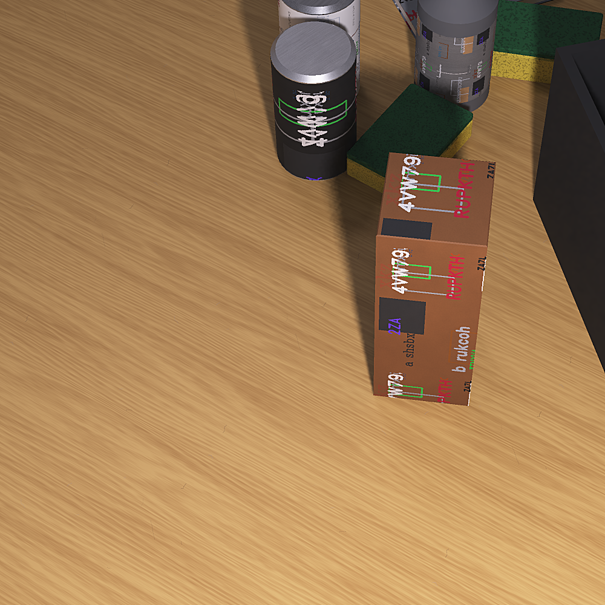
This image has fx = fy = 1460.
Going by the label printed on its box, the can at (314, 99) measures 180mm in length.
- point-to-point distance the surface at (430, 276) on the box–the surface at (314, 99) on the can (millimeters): 314
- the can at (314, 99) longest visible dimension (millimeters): 180
